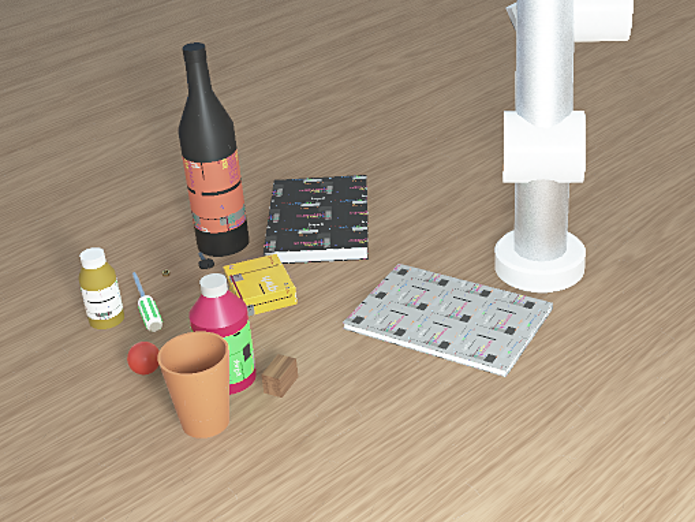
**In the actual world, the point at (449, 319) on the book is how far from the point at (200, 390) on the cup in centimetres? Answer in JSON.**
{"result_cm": 35}

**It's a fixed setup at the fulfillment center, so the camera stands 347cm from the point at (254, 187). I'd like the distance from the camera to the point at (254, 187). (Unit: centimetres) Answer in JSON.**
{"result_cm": 347}

